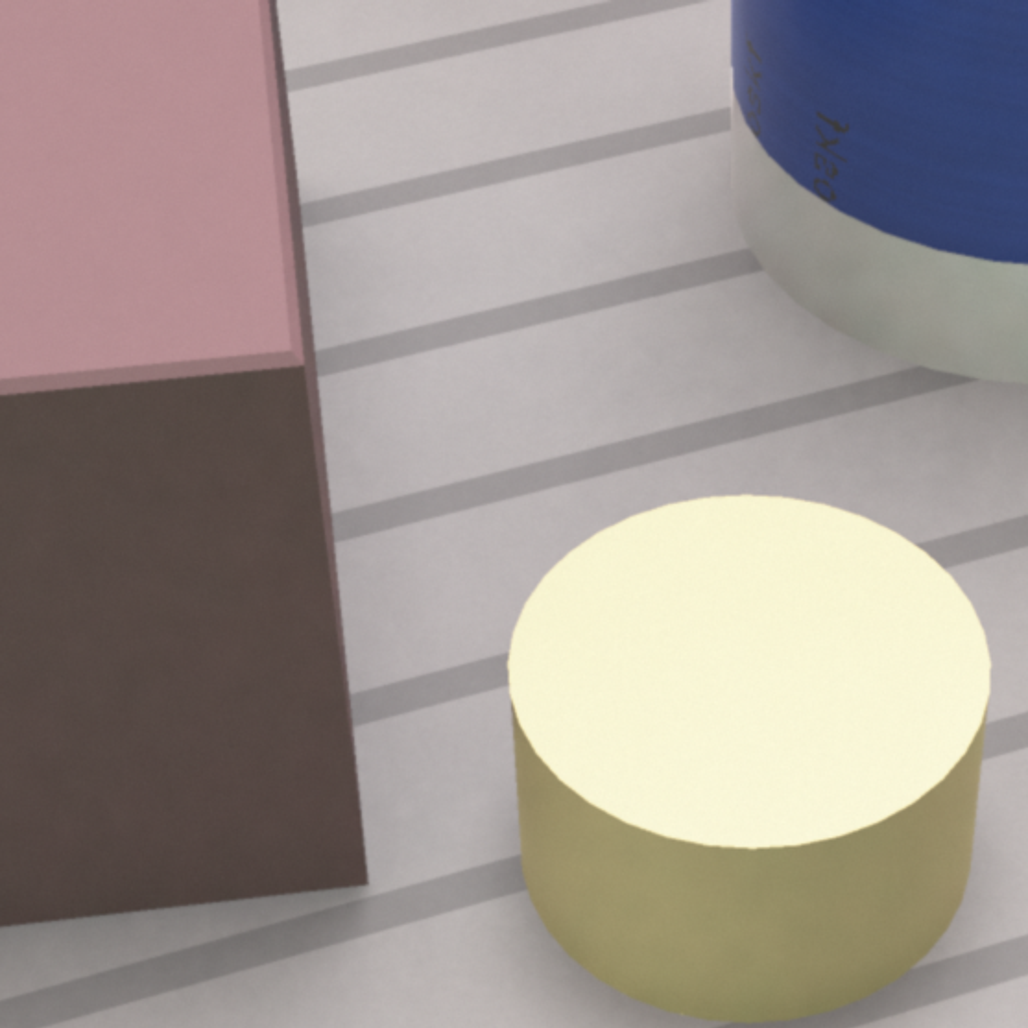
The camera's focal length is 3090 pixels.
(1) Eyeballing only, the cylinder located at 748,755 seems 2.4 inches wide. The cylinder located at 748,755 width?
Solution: 1.5 inches
